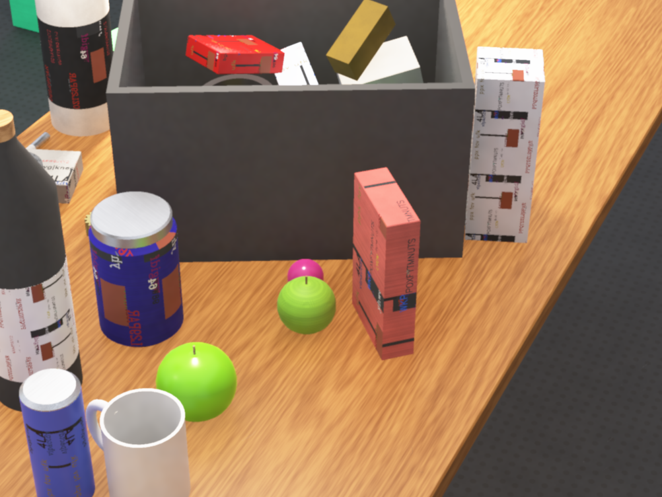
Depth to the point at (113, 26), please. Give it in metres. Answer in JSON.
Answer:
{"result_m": 3.43}
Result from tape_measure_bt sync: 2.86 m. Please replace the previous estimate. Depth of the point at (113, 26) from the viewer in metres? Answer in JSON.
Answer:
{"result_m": 2.86}
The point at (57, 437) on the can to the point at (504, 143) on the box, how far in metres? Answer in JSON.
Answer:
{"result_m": 0.5}
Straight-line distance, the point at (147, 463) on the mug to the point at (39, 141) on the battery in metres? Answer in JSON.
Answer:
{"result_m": 0.54}
